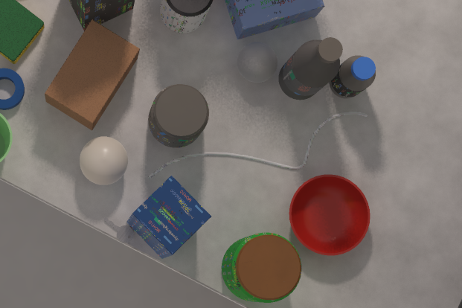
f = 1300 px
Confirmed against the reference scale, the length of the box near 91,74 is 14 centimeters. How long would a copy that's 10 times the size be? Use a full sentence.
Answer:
That comes to 140 centimeters.
